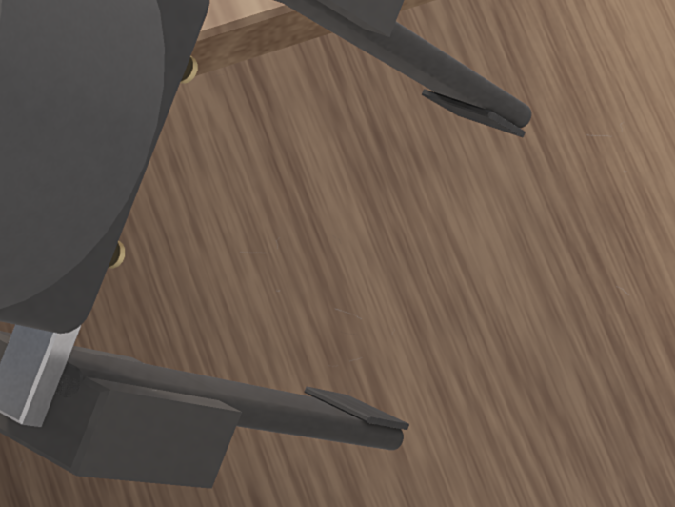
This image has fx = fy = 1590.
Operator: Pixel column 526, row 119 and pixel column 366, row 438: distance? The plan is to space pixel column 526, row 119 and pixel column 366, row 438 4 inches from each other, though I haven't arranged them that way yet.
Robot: Approx. 3 inches.
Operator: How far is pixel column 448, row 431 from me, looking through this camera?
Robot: Approx. 48 inches.
